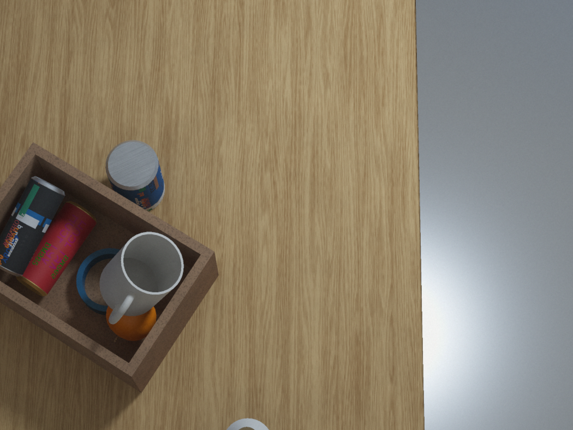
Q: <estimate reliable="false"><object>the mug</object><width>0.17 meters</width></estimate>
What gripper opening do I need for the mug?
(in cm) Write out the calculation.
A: Distance from the camera ≈ 163.9 cm
Edge pixels: (114, 255), (159, 301)
Apparent size = √((159 − 114)² + (301 − 255)²) = 64 px
Focal length ≈ 1270 px
Actual size = distance from the camera × apparent size ÷ focal length = 163.9 × 64 ÷ 1270 = 8.3 cm
